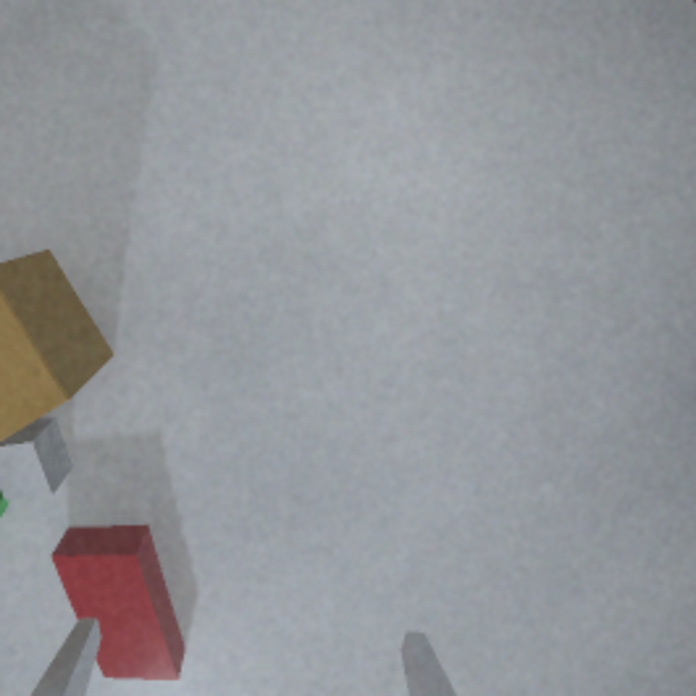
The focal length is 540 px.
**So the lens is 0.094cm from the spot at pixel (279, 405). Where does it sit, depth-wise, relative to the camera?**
That 0.094cm doesn't fit this picture. I'd estimate 24cm.

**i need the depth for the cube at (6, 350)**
16.3cm.

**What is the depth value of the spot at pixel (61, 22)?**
18cm.

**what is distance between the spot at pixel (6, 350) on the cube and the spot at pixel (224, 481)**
12.3cm.

